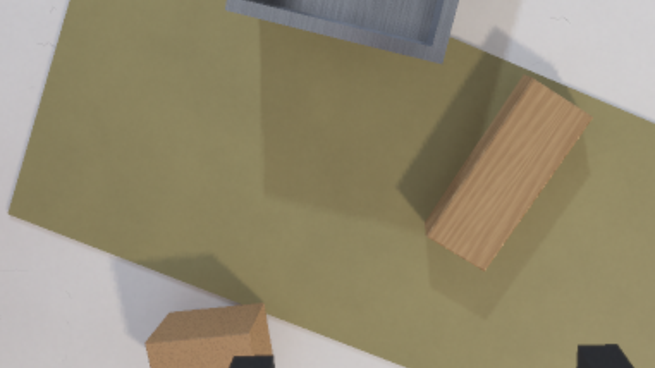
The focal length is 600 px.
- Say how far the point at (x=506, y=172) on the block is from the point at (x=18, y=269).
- 36.3 cm.
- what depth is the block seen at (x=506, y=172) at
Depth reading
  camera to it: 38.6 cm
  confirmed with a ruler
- 38.6 cm.
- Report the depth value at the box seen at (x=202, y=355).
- 42.8 cm.
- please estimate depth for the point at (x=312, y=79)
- 41.6 cm.
